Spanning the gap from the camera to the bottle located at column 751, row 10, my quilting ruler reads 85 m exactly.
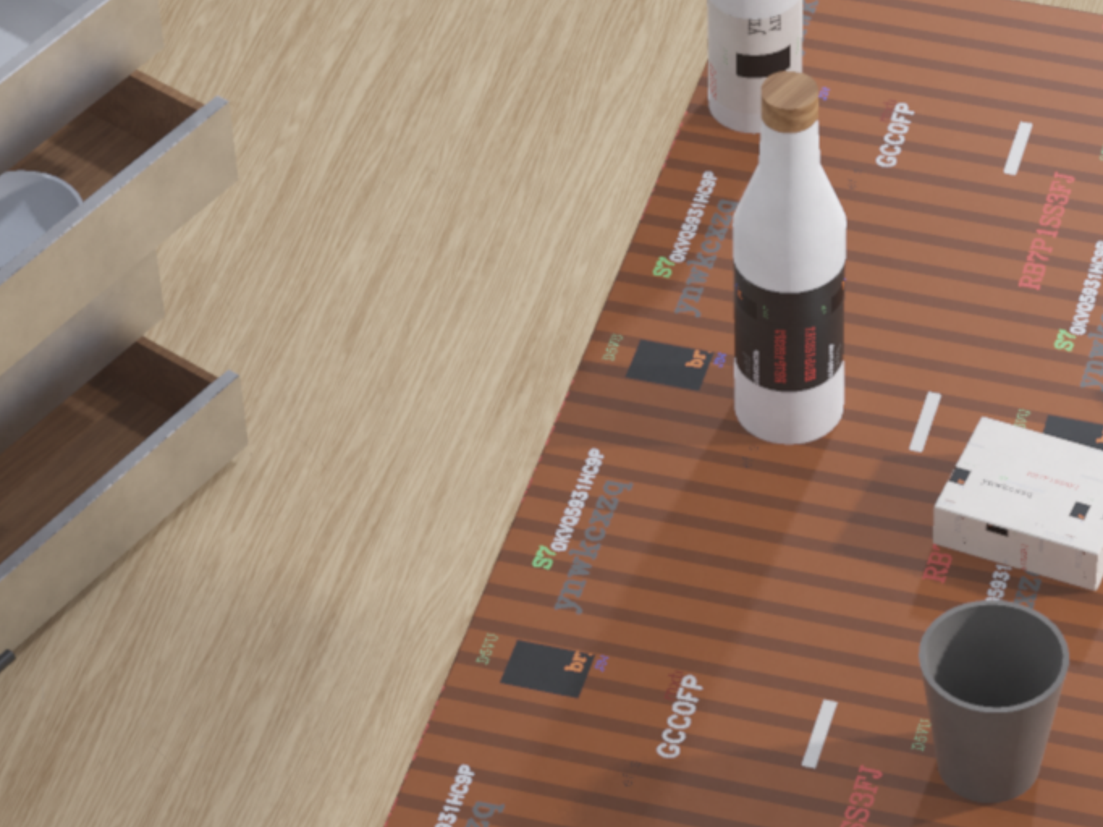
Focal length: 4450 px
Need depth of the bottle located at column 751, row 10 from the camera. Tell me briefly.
About 2.56 m, going by the photo. Is 85 m a typo?

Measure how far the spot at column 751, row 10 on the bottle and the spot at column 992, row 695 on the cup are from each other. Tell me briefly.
approx 0.48 m

